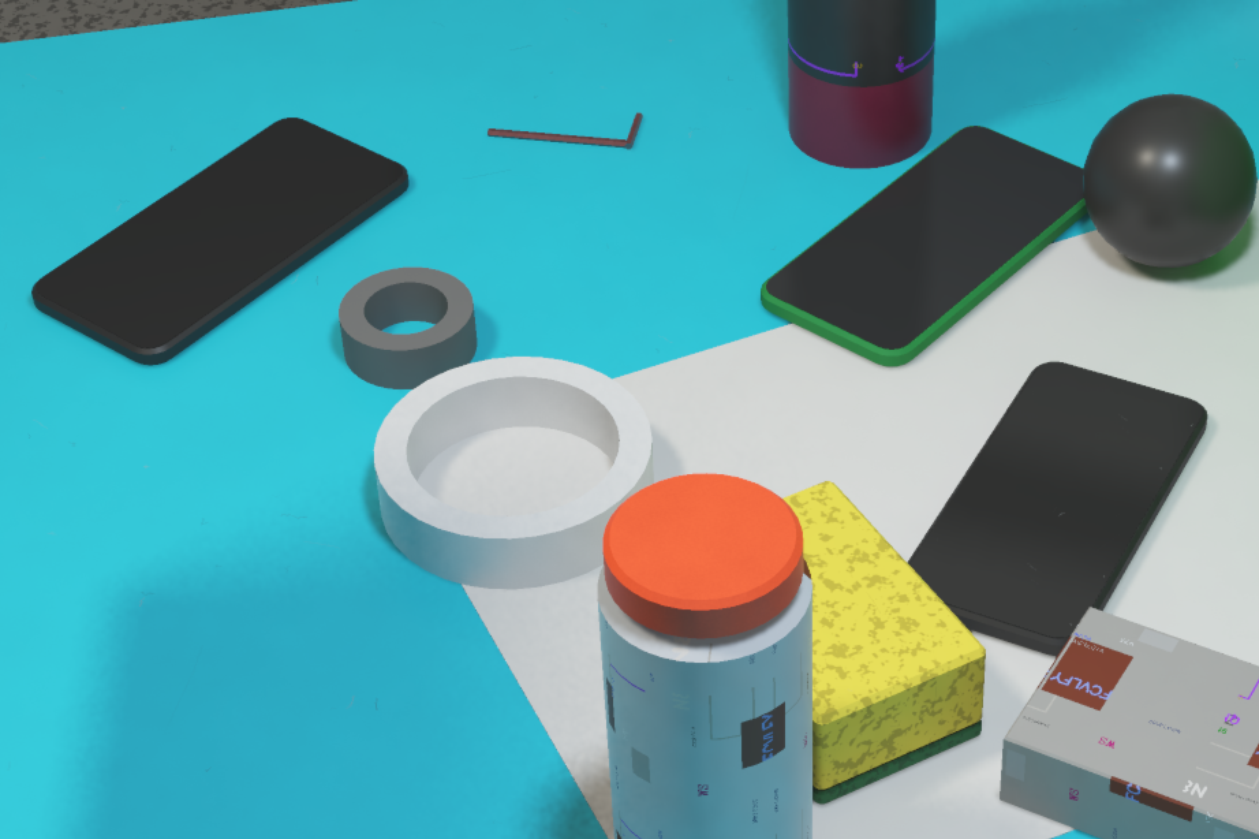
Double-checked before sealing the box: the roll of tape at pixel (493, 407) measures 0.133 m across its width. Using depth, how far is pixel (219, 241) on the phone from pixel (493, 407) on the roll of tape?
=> 0.217 m.
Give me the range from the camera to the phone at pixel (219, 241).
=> 1.565 m.
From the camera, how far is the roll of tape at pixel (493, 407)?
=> 1.449 m.
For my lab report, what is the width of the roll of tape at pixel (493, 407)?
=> 0.133 m.
